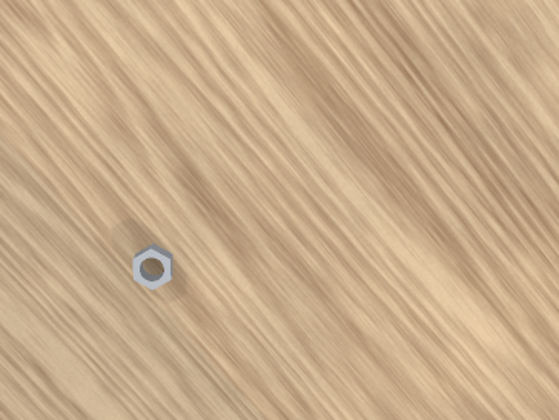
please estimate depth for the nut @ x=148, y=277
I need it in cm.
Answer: about 21 centimeters
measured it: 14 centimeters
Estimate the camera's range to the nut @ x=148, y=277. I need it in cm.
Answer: 14 centimeters
